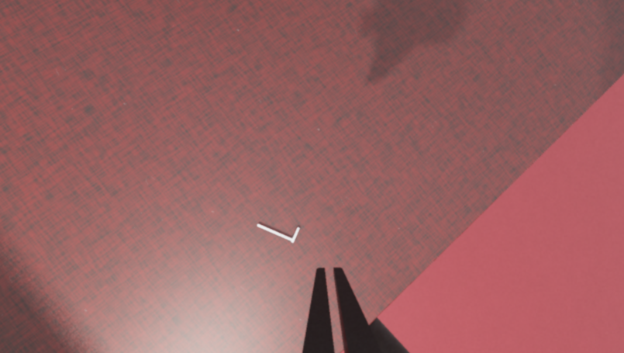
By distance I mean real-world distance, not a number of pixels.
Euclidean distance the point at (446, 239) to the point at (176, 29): 20.7 inches
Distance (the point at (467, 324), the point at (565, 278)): 22.1 inches
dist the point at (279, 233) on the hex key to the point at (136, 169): 8.6 inches
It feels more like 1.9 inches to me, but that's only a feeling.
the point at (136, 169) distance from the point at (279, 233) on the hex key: 8.6 inches
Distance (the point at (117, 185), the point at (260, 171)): 7.6 inches
